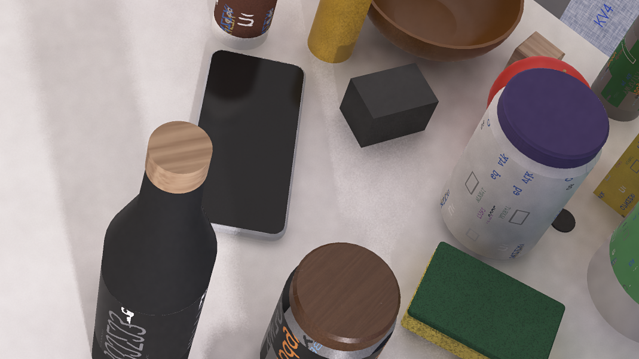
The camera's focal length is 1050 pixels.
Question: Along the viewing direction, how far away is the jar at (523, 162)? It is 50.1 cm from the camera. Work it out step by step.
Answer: Distance = 50.1 cm (given)
So the depth is 50.1 cm.
